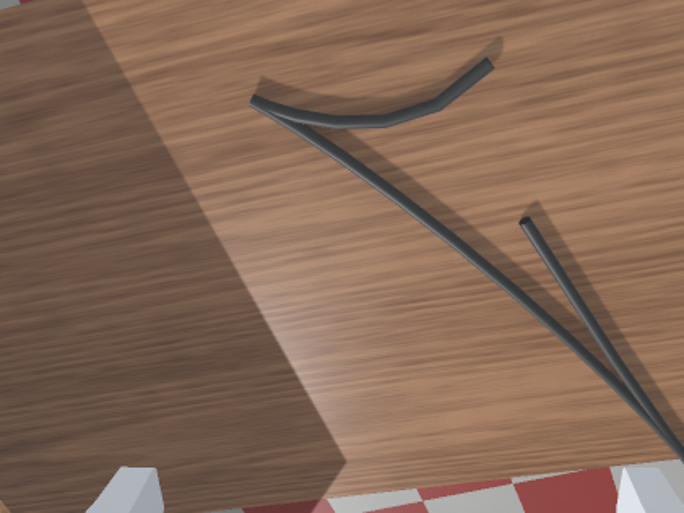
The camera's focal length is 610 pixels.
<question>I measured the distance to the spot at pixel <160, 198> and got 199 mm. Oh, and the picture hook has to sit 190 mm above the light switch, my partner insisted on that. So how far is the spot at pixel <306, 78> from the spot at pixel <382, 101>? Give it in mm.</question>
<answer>23</answer>
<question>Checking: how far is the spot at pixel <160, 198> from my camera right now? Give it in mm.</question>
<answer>199</answer>
